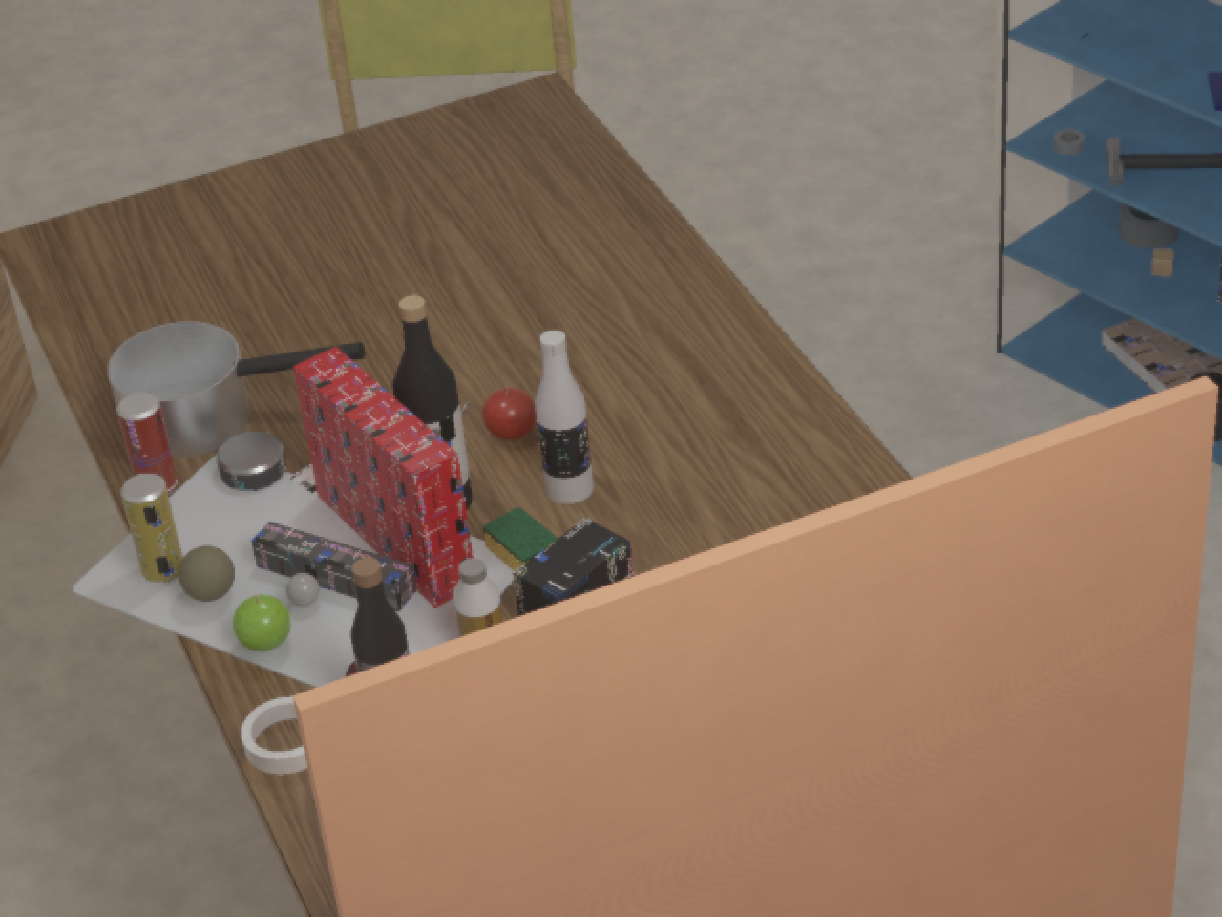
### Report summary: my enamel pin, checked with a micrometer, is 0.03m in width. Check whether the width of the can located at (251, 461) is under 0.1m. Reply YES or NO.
YES

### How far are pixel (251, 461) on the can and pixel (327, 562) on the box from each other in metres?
0.24m

